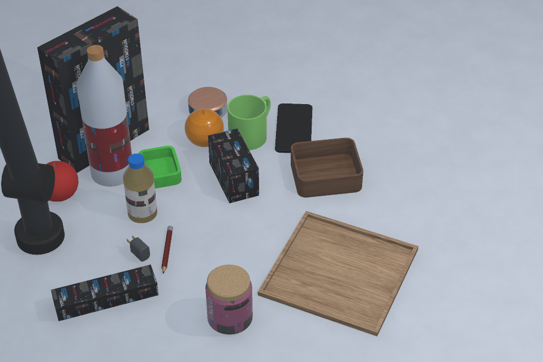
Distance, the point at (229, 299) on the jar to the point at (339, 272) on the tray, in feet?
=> ~0.9 feet
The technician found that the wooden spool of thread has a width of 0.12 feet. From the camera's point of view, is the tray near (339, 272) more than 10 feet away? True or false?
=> False
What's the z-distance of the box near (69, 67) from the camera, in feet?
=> ~6.6 feet
